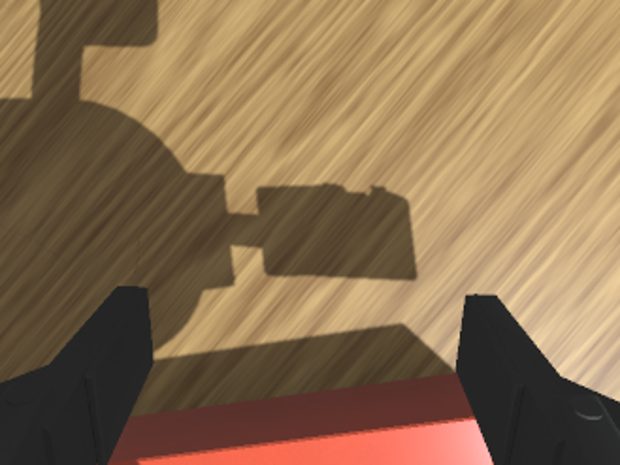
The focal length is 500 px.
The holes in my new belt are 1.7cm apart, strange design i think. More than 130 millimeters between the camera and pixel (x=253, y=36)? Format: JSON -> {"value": true}
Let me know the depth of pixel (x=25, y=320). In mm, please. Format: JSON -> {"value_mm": 199}
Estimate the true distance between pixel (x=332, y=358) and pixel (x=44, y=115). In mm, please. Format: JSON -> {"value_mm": 148}
